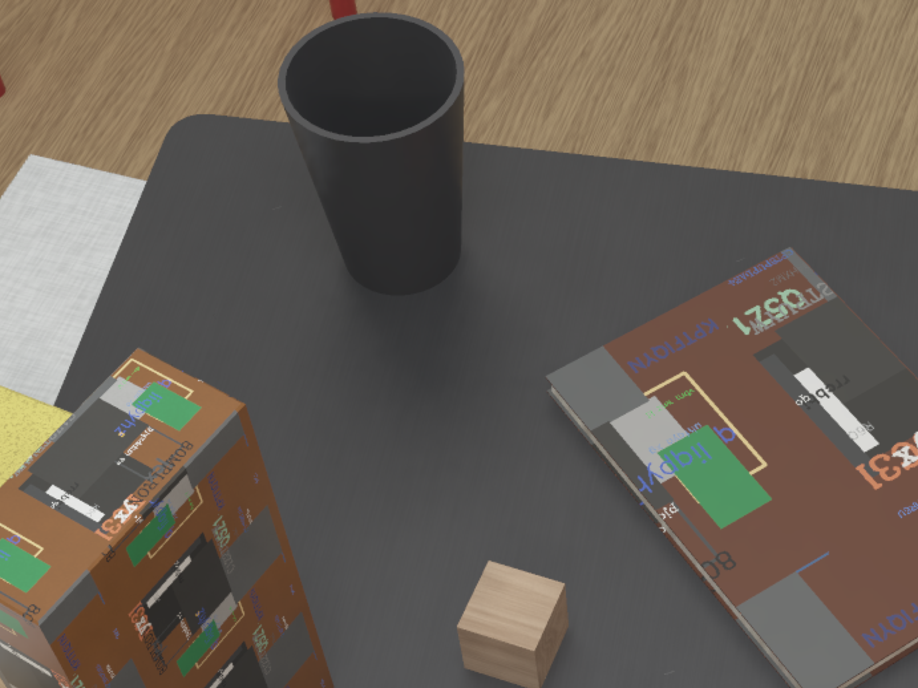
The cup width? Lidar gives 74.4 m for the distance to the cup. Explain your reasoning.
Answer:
74.4 m can't be right, so I'll go by the picture.
Distance ≈ 74.4 cm
Edge pixels: (312, 181), (463, 122)
Size in the image = √((463 − 312)² + (181 − 122)²) = 162 px
Focal length ≈ 1880 px
Real size = distance × size in the image ÷ focal length = 74.4 × 162 ÷ 1880 = 6.4 cm
